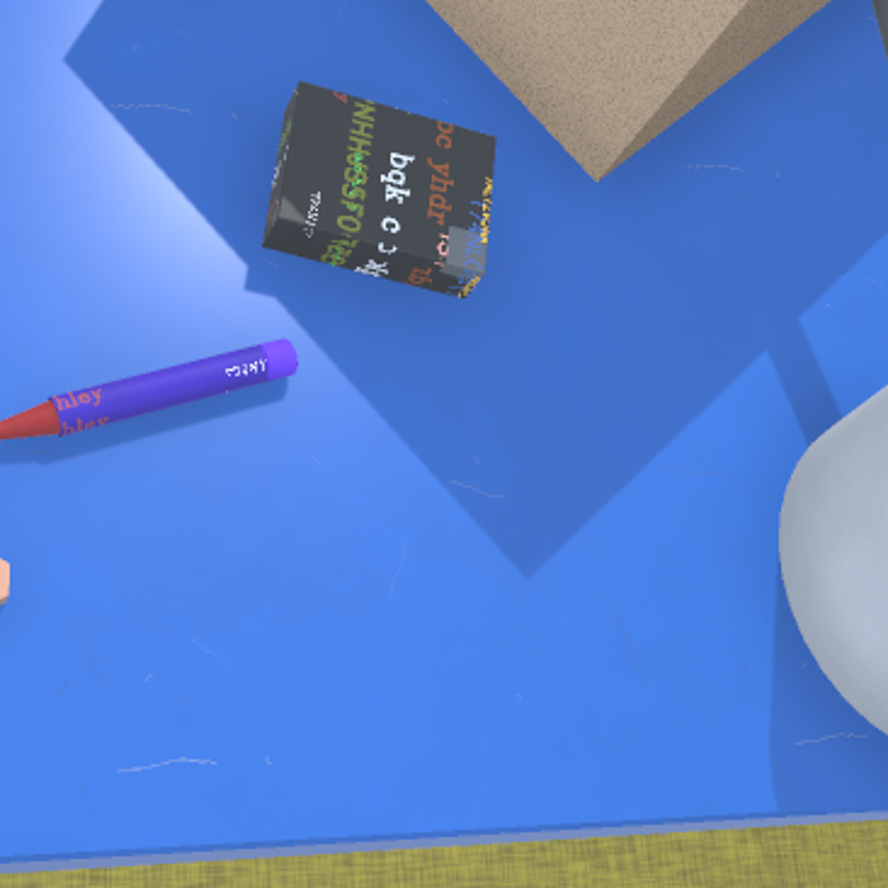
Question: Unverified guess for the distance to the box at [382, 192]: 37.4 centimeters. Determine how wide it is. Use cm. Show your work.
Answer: Depth ≈ 66.1 cm
Edges: (277, 162), (488, 217)
Size in the image = √((488 - 277)² + (217 - 162)²) = 218 px
Focal length ≈ 1560 px
Real size = depth · size in the image / focal length = 66.1 · 218 / 1560 = 9.2 cm
